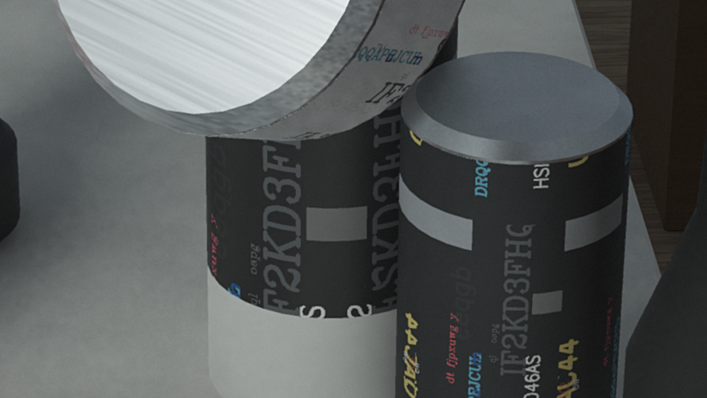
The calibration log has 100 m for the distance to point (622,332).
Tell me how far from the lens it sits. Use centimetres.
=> About 99.7cm, going by the photo. Is 100 m a typo?
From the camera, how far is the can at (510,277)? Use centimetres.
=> 86.3cm
